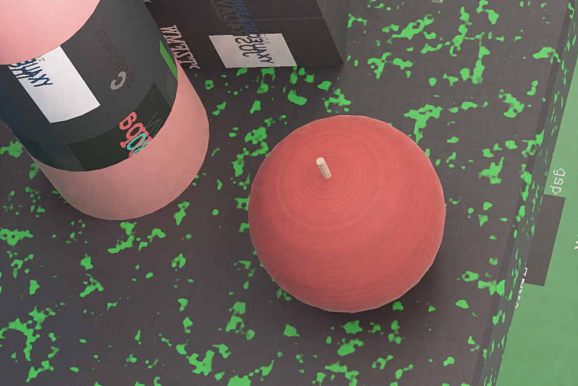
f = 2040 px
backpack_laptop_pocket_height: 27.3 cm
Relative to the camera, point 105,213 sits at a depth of 70.7 cm.
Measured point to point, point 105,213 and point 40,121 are 7.2 cm apart.
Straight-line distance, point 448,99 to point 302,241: 9.8 cm.
